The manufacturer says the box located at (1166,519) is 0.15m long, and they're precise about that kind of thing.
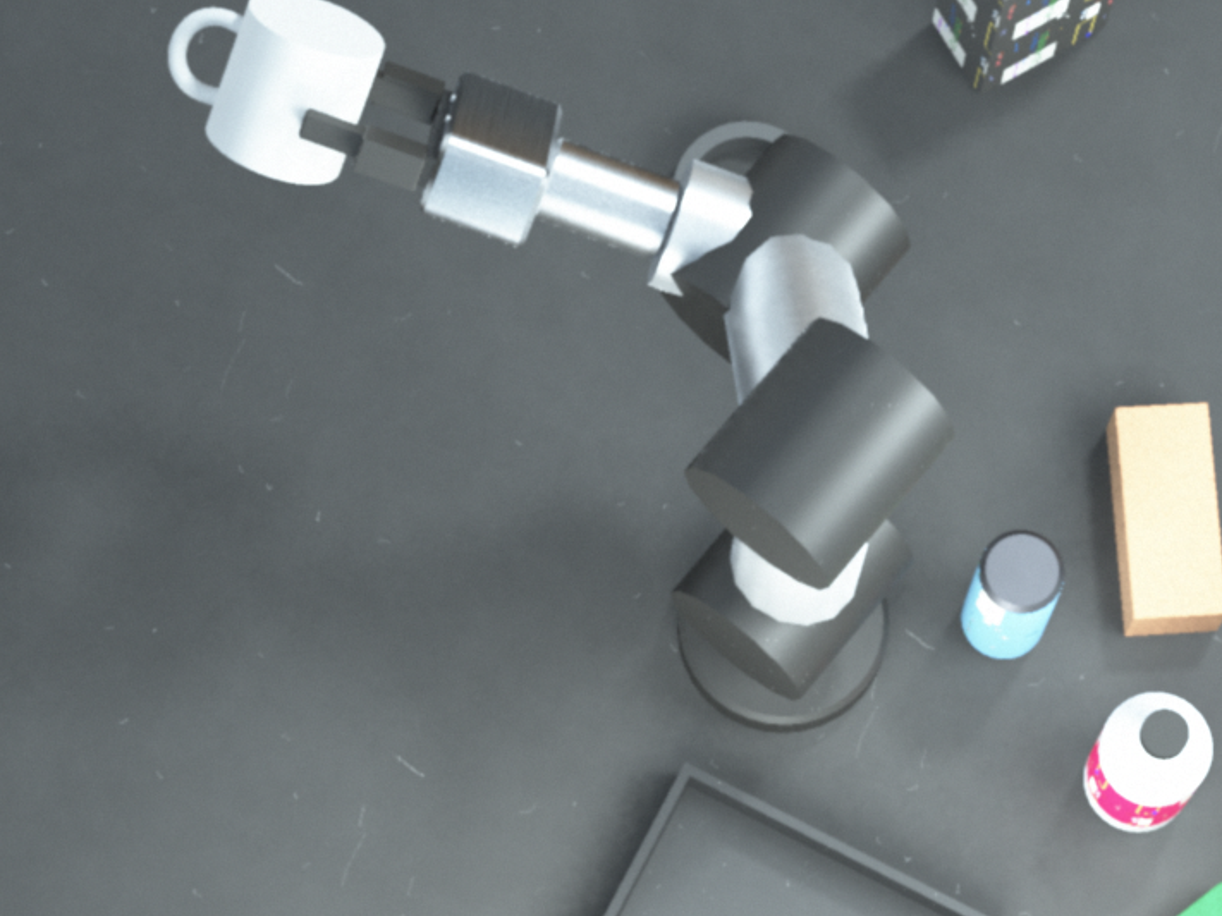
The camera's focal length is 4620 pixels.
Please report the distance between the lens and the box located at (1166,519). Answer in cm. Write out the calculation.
True size = 15.0 cm (from the question)
Edge pixels: (1156, 406), (1176, 632)
Size in the image = sqrt((1176 - 1156)^2 + (632 - 406)^2) = 227 px
Distance from the camera = focal length * true size / size in the image = 4620 * 15.0 / 227 = 305.3 cm
